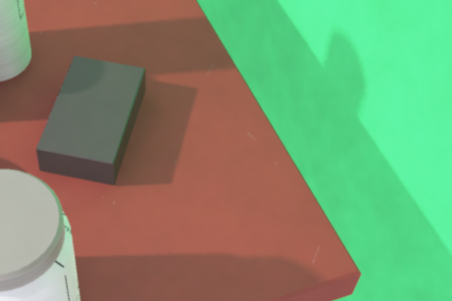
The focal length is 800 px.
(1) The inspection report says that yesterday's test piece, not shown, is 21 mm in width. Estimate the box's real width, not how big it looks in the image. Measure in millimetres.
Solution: About 54 mm
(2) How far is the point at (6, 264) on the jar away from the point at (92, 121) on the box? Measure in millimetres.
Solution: About 171 mm
